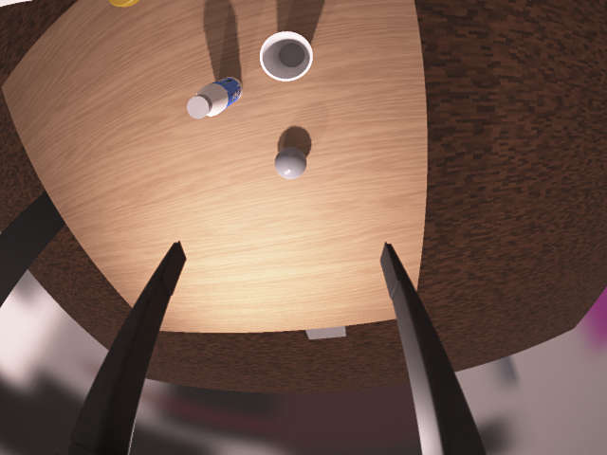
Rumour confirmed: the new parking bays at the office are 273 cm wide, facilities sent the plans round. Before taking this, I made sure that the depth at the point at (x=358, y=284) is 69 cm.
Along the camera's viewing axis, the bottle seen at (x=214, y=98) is 31 cm out.
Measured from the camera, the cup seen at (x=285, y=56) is 36 cm away.
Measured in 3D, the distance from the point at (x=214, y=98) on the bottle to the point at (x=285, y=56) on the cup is 15 cm.
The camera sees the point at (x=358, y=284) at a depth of 69 cm.
